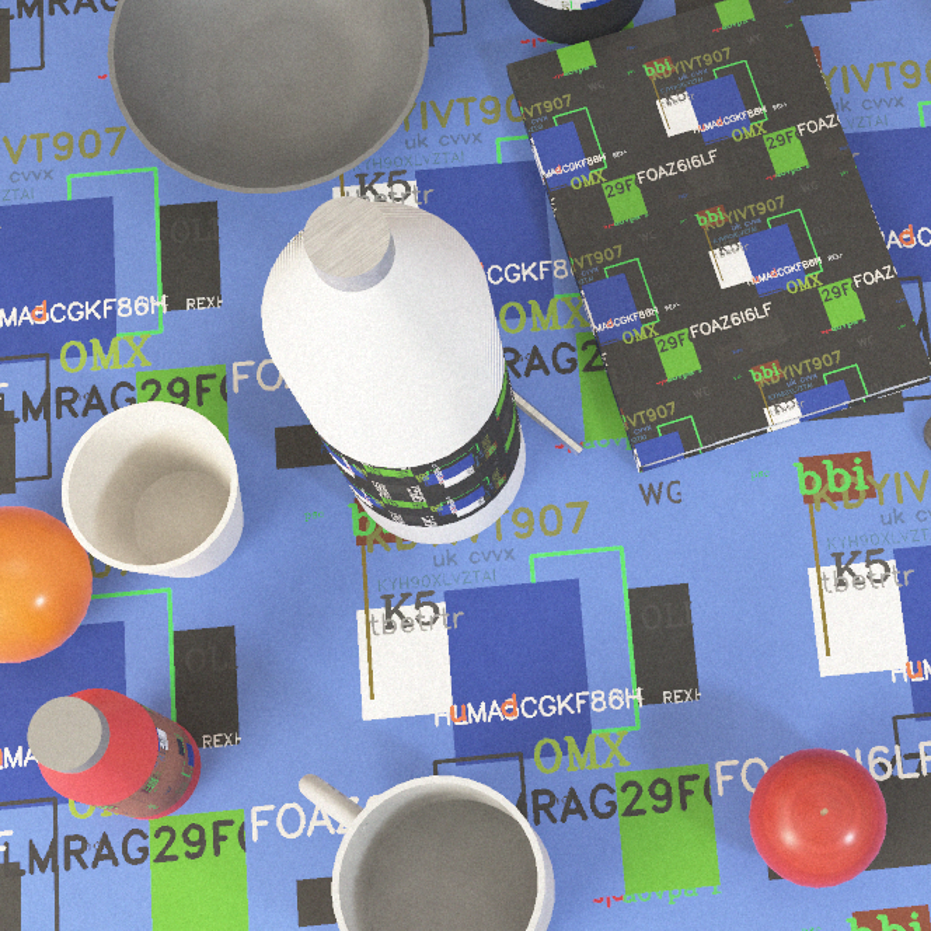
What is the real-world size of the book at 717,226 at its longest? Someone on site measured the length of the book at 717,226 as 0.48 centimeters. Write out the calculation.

0.48 centimeters can't be right, so I'll go by the picture.
Depth ~ 101.9 cm
Edge pixels: (653, 21), (787, 425)
Size in the image = sqrt((787 - 653)**2 + (425 - 21)**2) = 426 px
Focal length ~ 2010 px
Real size = depth * size in the image / focal length = 101.9 * 426 / 2010 = 21.6 cm
